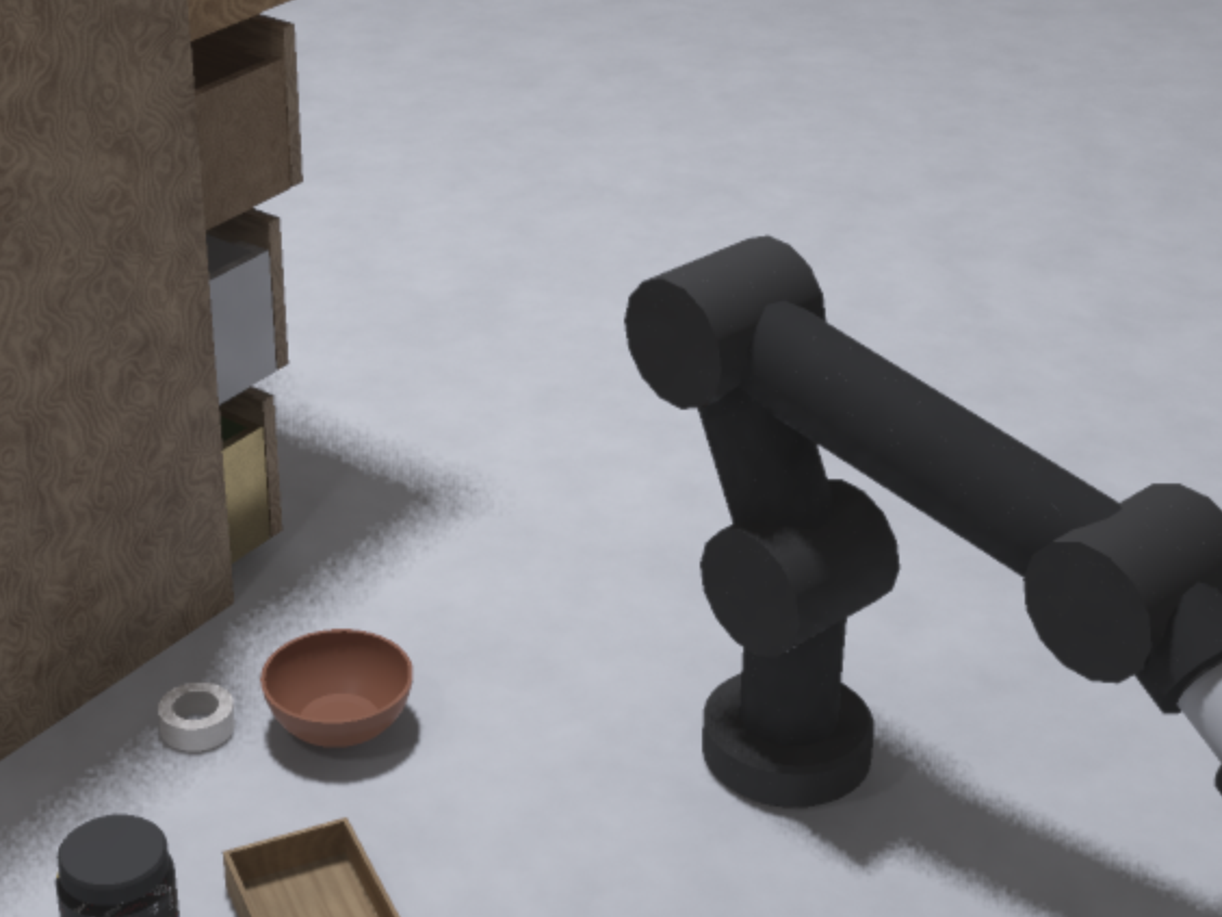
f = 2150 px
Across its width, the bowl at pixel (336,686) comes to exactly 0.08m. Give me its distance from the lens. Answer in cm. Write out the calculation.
True span ≈ 8.0 cm (from the question)
Endpoints: (263, 688), (410, 688)
Span in pixels = 410 − 263 = 147 px
Depth = focal length × true span ÷ span in pixels = 2150 × 8.0 ÷ 147 = 117.0 cm
